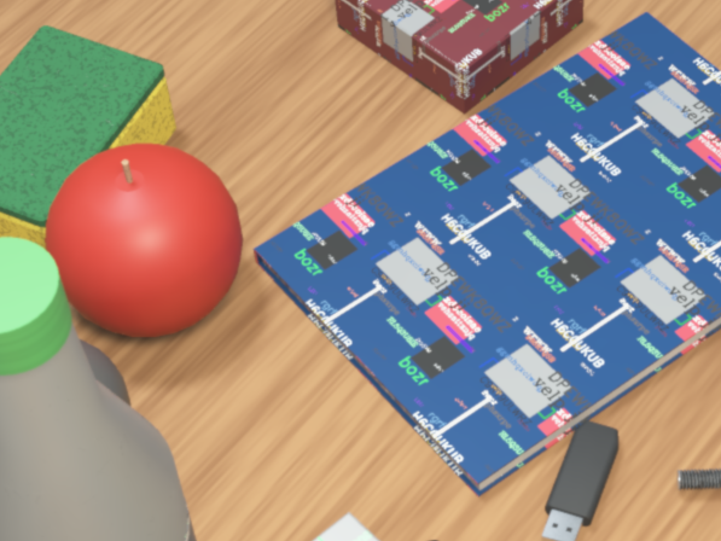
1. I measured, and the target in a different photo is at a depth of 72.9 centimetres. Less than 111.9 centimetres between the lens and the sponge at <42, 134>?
yes
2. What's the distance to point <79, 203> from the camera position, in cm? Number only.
69.8
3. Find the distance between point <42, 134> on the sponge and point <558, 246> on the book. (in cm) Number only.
21
